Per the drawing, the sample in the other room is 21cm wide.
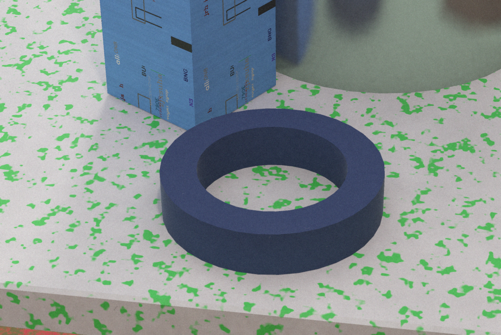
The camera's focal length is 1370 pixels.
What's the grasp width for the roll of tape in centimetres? around 11 cm
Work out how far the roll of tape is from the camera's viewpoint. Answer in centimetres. around 64.5 cm
